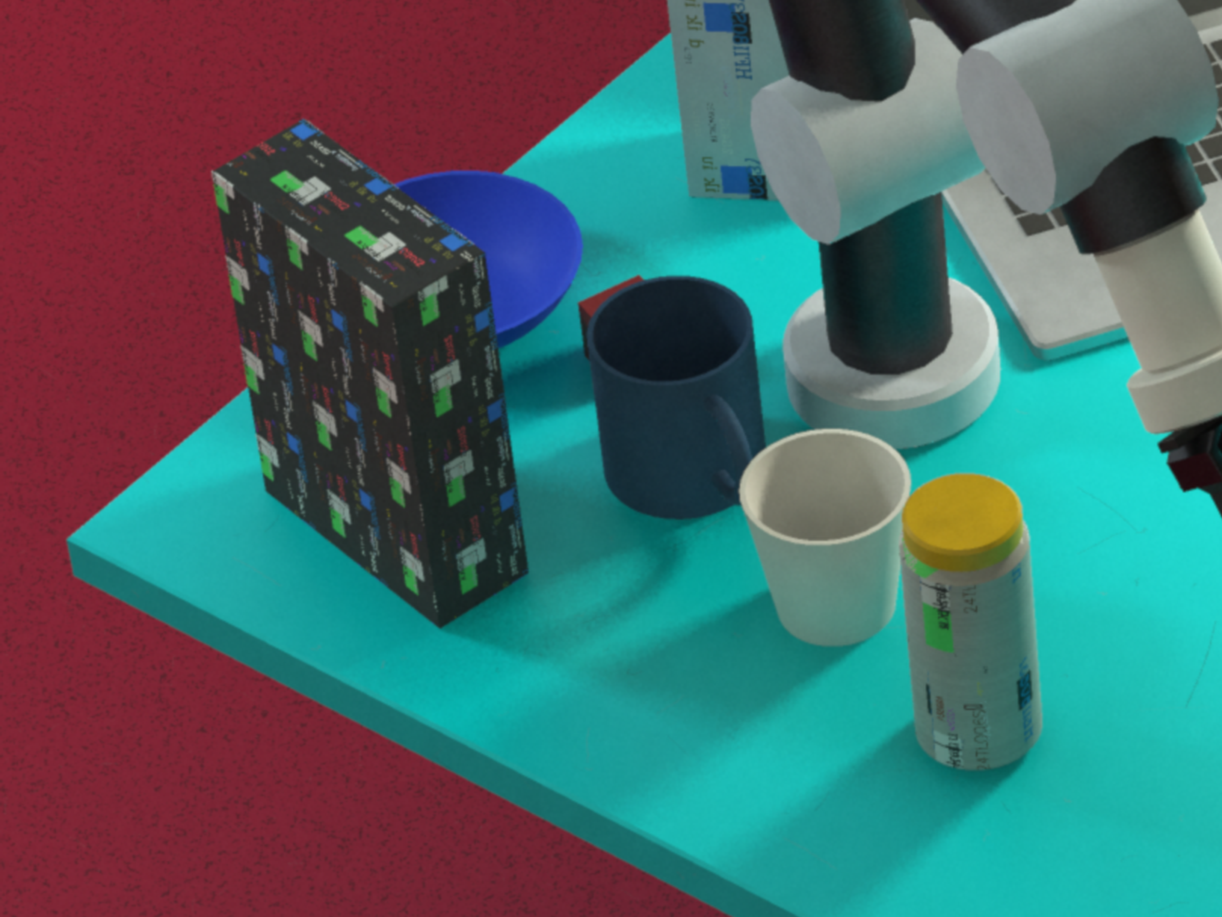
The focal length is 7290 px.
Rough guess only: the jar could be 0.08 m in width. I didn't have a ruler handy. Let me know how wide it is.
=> Around 0.06 m.
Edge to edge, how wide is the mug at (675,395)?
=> Around 0.09 m.
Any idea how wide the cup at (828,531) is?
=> Around 0.08 m.
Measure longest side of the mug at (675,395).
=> Around 0.13 m.
